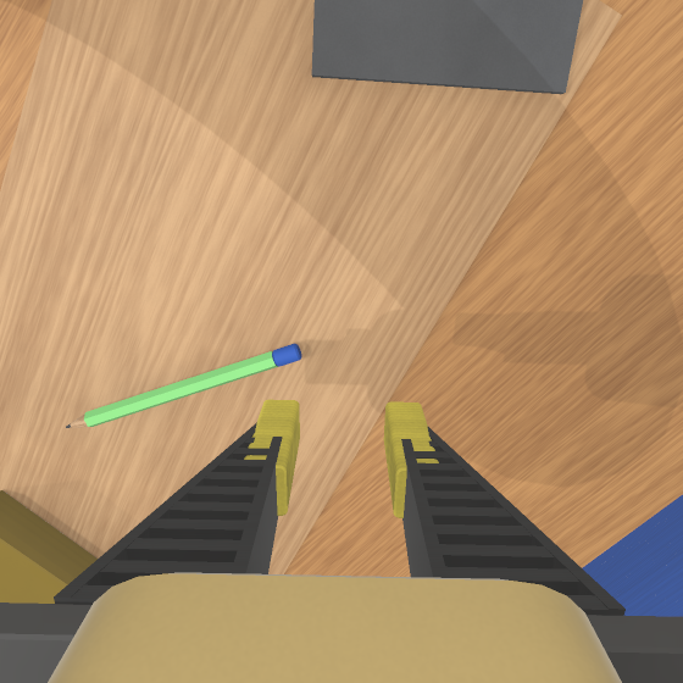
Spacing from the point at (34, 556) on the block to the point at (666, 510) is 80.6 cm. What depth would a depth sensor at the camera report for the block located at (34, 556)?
The block located at (34, 556) has a depth from the camera of 34.1 cm.

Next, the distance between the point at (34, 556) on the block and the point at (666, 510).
The Euclidean distance from the point at (34, 556) on the block to the point at (666, 510) measures 80.6 cm.

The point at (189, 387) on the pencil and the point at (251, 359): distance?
Measured in 3D, the distance from the point at (189, 387) on the pencil to the point at (251, 359) is 4.7 cm.

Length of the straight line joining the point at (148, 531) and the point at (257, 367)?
The direct distance between the point at (148, 531) and the point at (257, 367) works out to 19.9 cm.

